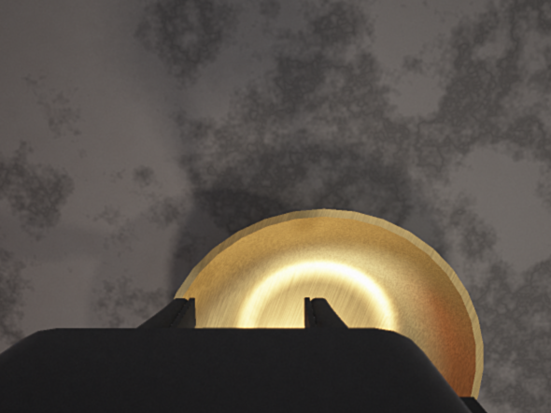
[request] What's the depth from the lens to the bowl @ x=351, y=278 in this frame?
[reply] 0.145m.
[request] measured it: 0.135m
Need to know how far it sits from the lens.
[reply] 0.135m.
